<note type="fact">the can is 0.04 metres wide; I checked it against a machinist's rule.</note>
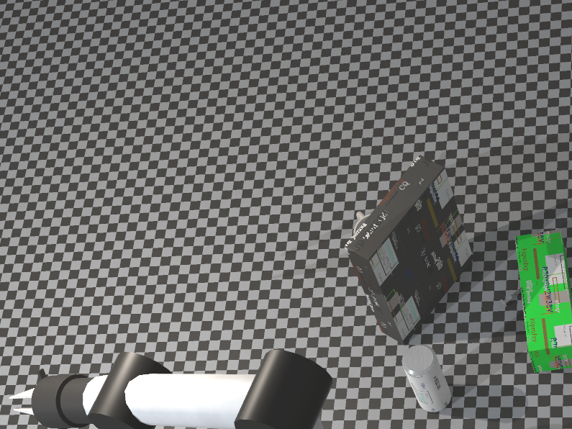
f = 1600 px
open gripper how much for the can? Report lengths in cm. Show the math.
True size ~ 4.0 cm (as stated)
There's nothing to calculate: the width is 4.0 cm.
